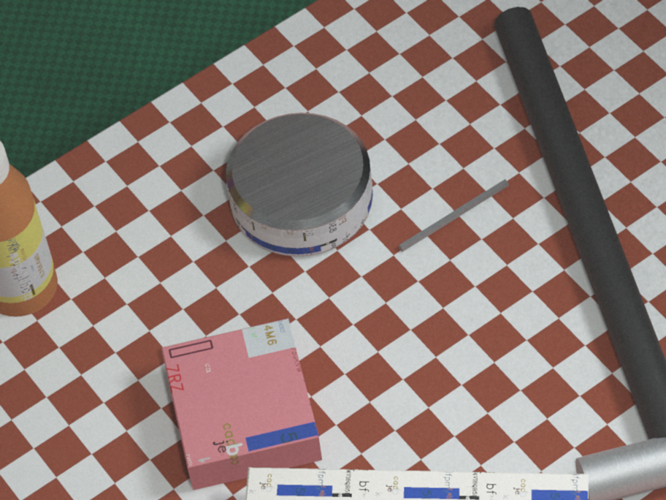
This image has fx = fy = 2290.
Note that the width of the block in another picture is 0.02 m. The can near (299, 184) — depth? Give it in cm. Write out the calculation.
True size ≈ 8.4 cm
Edges: (228, 191), (371, 177)
Apparent size = √((371 - 228)² + (191 - 177)²) = 144 px
Distance from the camera = focal length · true size / apparent size = 2290 · 8.4 / 144 = 133.6 cm
